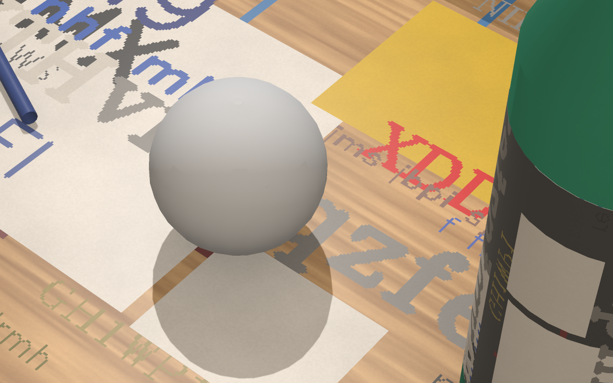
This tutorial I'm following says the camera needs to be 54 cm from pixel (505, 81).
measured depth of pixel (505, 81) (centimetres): 51
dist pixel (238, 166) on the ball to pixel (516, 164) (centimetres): 10
